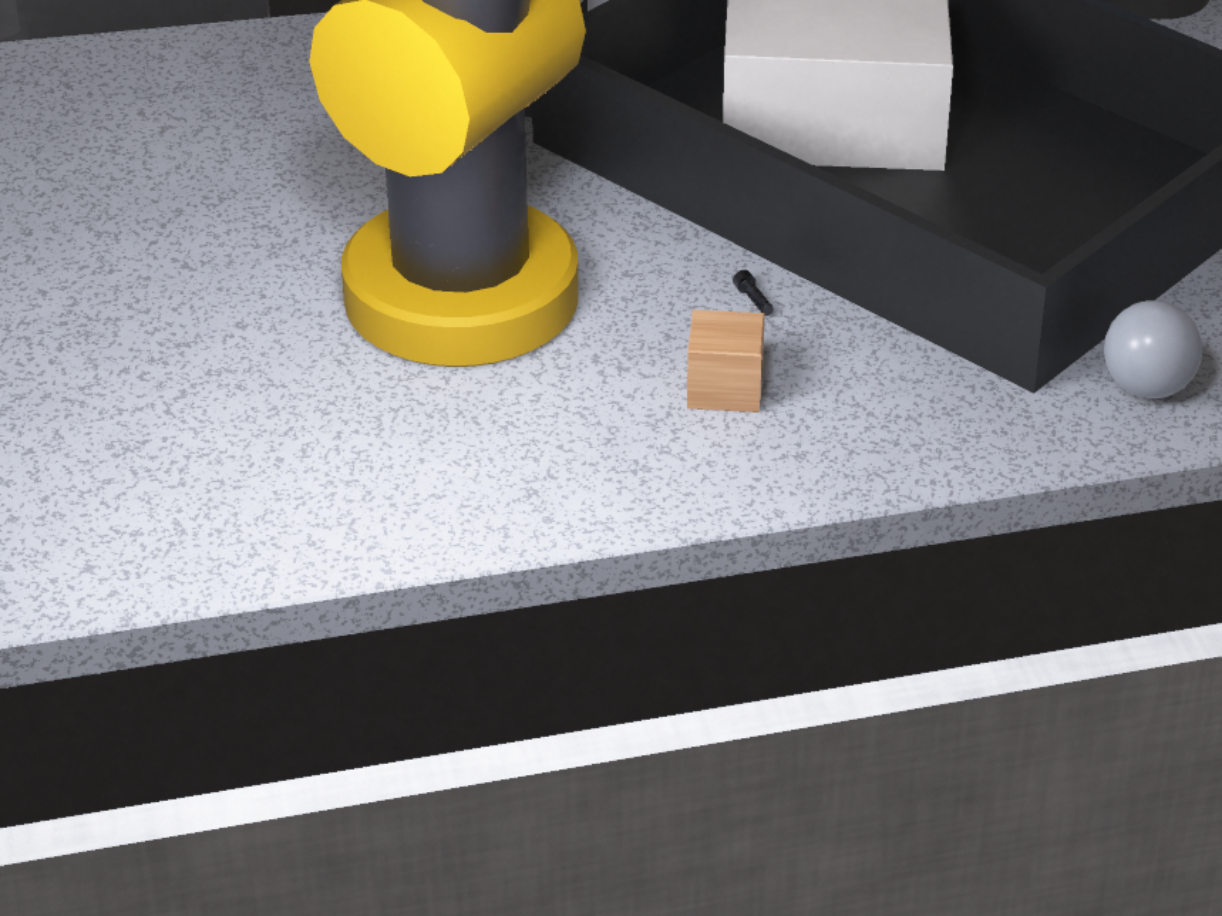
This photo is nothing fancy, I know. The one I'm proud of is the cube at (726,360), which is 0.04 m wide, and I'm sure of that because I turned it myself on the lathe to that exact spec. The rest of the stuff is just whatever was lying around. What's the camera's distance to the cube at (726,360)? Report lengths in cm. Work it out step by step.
True span = 4.0 cm (your figure)
Opposite edges: (687, 359), (761, 362)
Span in pixels = √((761 − 687)² + (362 − 359)²) = 74 px
Focal length ≈ 2670 px
Depth = focal length × true span / span in pixels = 2670 × 4.0 / 74 = 144.3 cm
